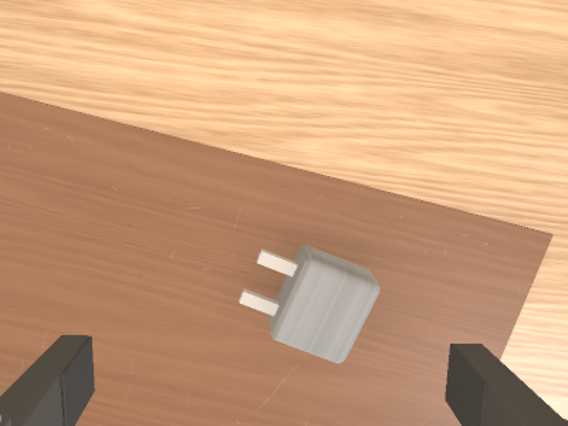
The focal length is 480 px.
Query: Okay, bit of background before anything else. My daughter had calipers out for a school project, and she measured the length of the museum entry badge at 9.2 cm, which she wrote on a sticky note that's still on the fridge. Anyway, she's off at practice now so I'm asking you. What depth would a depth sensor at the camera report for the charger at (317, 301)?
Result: 22.4 cm.
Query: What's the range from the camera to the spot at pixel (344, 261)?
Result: 23.8 cm.
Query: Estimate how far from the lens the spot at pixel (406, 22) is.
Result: 22.2 cm.
